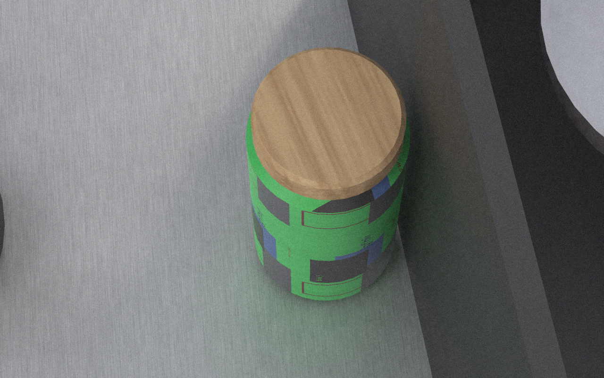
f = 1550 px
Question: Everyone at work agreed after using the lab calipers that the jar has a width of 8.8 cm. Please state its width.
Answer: 8.8 cm

